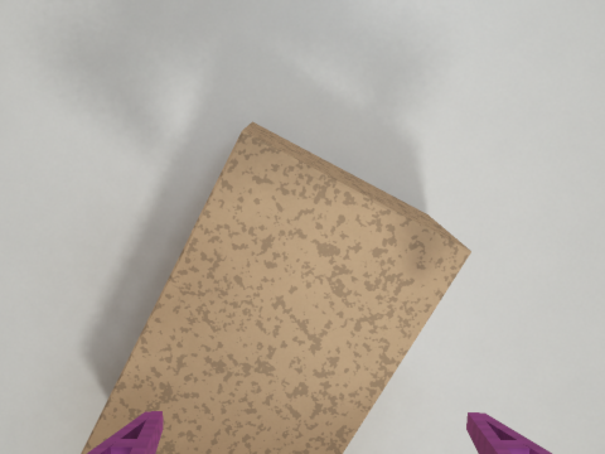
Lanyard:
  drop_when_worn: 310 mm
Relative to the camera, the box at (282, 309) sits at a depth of 189 mm.
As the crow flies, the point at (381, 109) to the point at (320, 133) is 28 mm.
